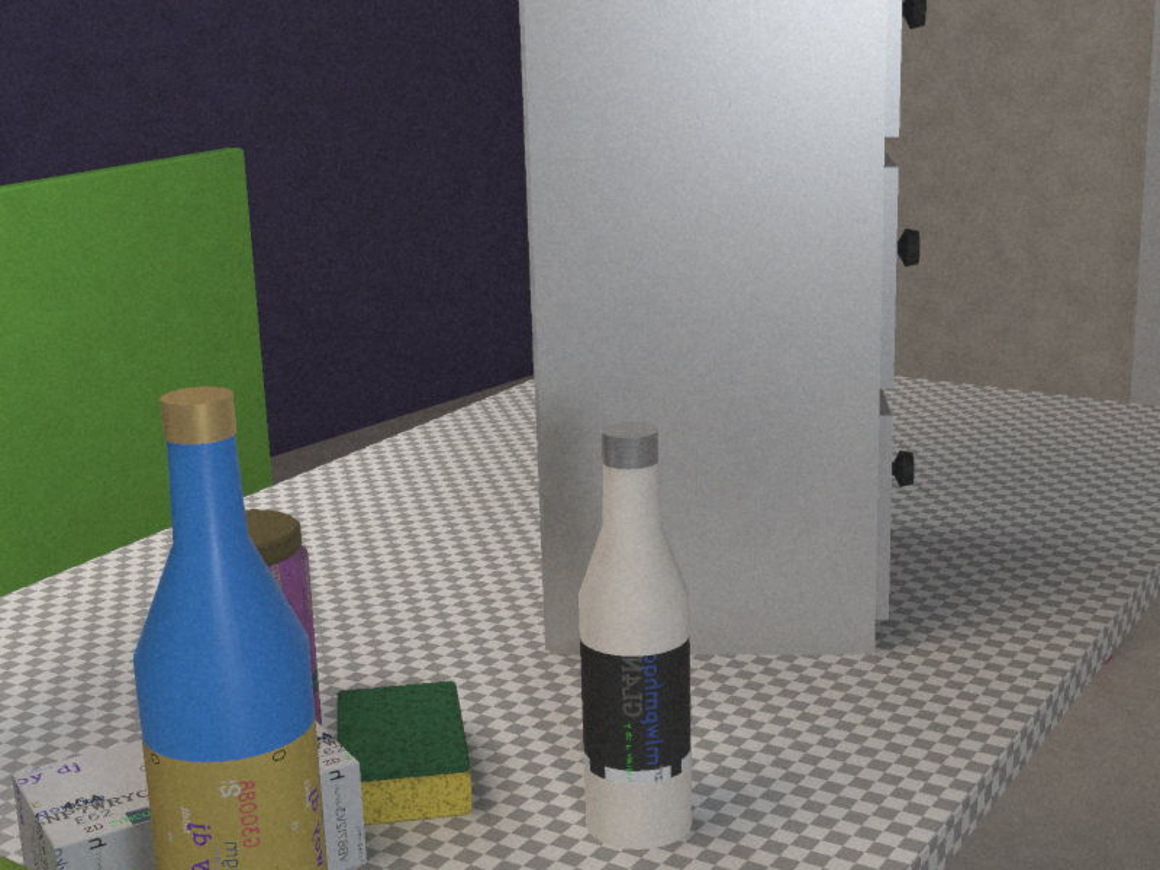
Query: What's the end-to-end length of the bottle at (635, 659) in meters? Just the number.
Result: 0.236
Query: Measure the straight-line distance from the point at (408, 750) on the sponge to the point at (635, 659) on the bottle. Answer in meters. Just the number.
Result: 0.165
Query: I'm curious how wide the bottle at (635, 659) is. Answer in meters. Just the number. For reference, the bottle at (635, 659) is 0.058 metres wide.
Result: 0.058
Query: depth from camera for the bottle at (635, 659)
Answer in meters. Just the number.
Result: 0.89
